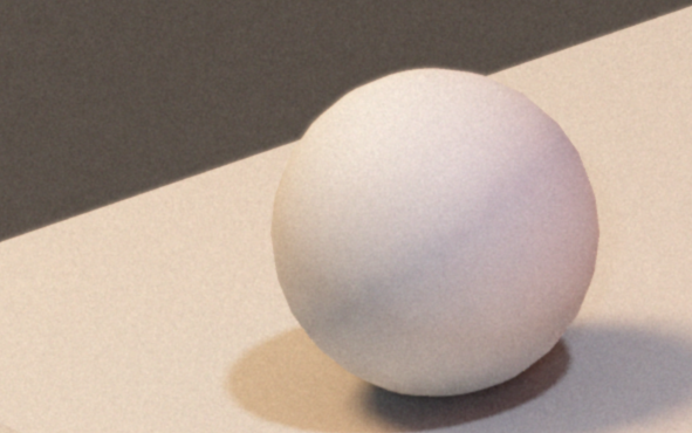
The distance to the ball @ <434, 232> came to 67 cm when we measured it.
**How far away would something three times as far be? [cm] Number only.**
201

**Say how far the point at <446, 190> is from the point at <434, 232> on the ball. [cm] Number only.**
0.5

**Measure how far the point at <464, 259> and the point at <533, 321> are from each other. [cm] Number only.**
1.2

